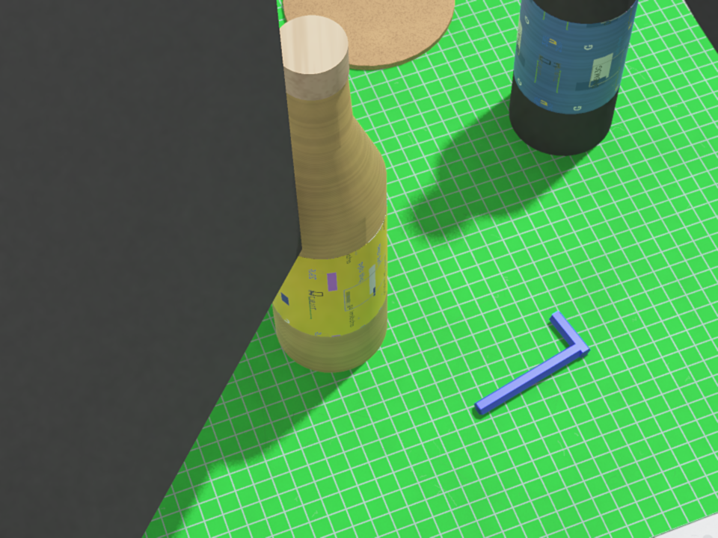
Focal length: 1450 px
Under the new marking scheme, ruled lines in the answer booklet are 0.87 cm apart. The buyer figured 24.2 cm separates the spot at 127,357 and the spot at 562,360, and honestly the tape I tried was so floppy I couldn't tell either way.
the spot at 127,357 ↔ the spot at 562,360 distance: 31.6 cm
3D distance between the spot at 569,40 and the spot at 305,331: 20 cm
